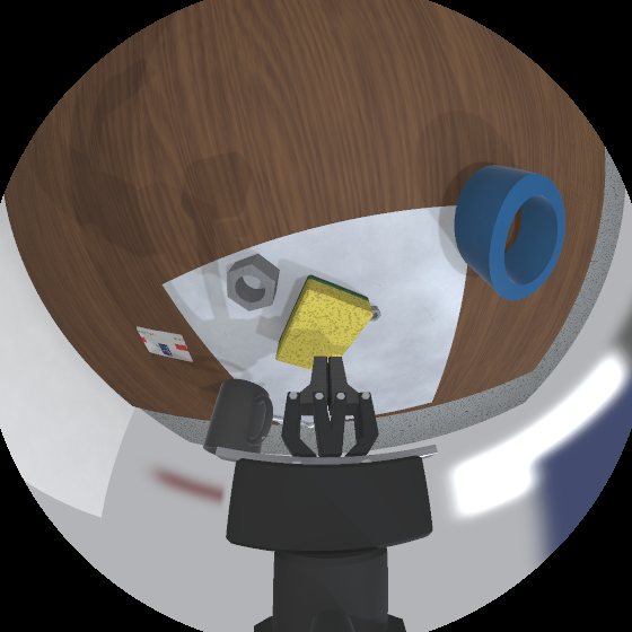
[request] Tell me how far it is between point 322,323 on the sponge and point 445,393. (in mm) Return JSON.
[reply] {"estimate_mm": 295}
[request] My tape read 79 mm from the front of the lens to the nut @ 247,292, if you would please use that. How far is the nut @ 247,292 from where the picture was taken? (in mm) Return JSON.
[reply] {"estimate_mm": 79}
